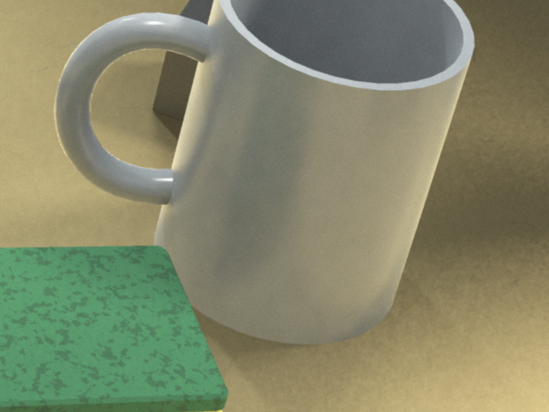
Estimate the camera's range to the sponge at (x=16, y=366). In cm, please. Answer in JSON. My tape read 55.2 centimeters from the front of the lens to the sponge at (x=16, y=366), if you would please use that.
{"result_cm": 55.2}
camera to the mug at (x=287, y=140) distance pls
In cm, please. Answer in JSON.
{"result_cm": 58.4}
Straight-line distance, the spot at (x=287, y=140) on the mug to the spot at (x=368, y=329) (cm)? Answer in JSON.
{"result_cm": 6}
